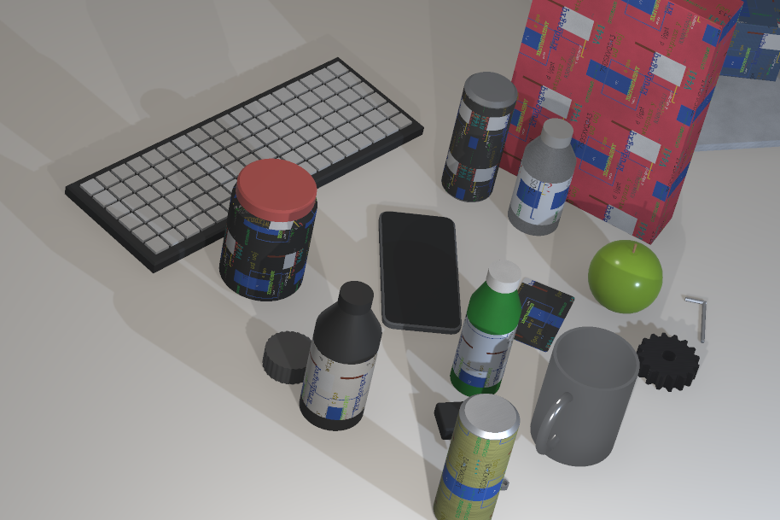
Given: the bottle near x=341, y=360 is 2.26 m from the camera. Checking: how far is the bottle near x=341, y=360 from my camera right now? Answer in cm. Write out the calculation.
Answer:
Depth ≈ 226.0 cm (given)
No estimate is needed, so the answer is 226.0 cm.
